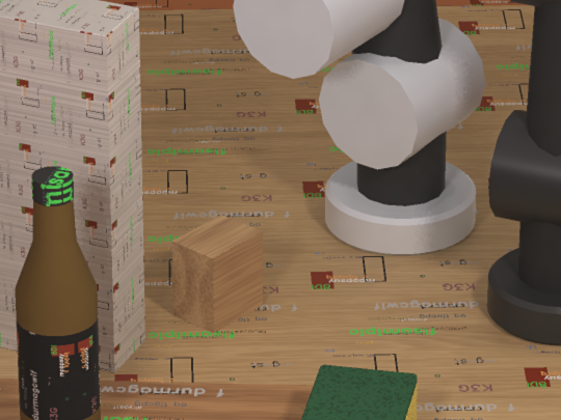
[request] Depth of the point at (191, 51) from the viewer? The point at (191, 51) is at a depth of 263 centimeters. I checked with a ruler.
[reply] 263 centimeters.
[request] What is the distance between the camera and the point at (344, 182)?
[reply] 238 centimeters.
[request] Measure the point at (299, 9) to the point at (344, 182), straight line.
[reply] 19 centimeters.
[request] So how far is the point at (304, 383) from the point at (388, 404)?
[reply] 10 centimeters.
